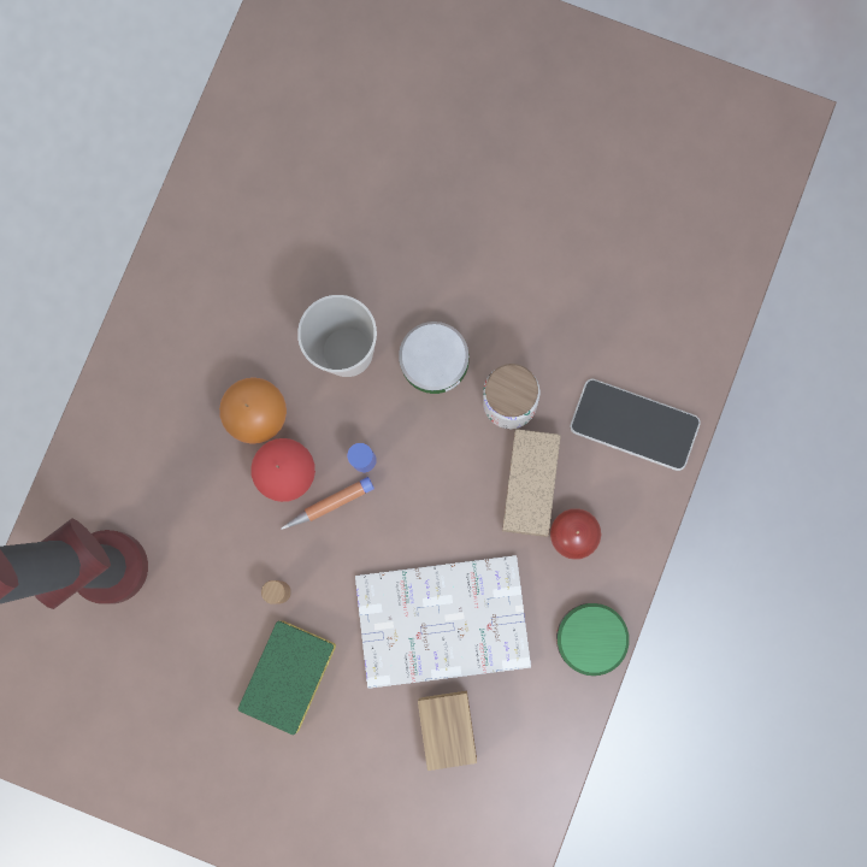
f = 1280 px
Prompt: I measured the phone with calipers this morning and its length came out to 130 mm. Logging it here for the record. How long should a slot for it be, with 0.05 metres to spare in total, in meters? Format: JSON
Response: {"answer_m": 0.18}

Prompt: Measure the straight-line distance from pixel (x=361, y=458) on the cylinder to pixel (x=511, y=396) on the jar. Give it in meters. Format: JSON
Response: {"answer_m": 0.17}

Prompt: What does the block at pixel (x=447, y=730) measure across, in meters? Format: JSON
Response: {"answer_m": 0.05}

